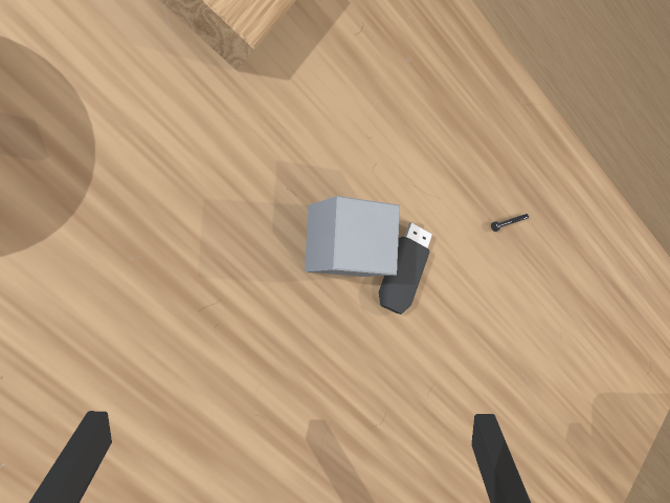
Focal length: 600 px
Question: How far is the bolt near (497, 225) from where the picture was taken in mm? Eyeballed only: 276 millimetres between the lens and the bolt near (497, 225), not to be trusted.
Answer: 339 millimetres

